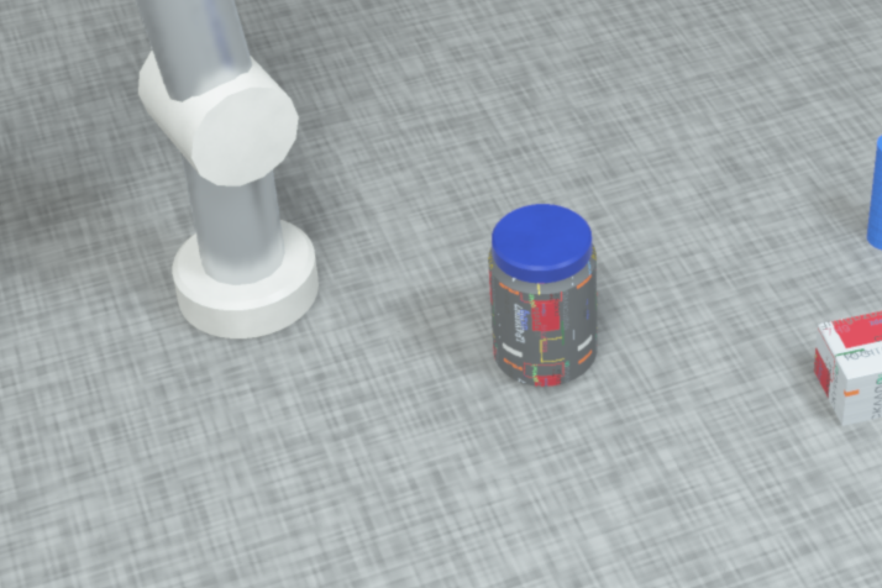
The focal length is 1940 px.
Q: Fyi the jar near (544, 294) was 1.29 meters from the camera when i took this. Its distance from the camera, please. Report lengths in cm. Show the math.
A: Distance ≈ 129.0 cm (given)
So the depth is 129.0 cm.
